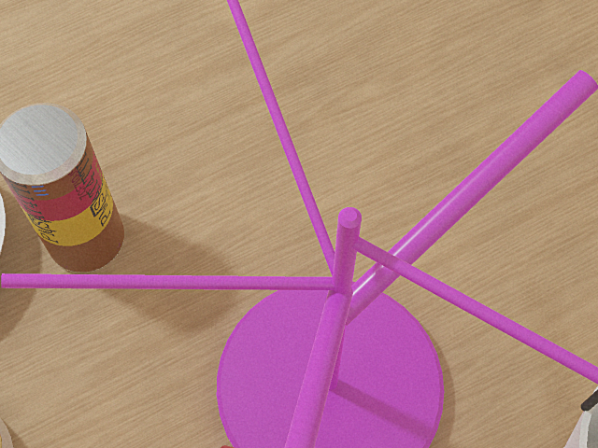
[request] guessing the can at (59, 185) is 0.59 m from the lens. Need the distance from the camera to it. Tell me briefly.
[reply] The depth is 0.51 m.
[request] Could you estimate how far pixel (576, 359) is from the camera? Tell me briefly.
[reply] The depth is 0.35 m.
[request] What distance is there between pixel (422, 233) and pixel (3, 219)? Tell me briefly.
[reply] The distance is about 0.29 m.
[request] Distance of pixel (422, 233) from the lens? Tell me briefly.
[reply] The camera is 0.45 m from pixel (422, 233).
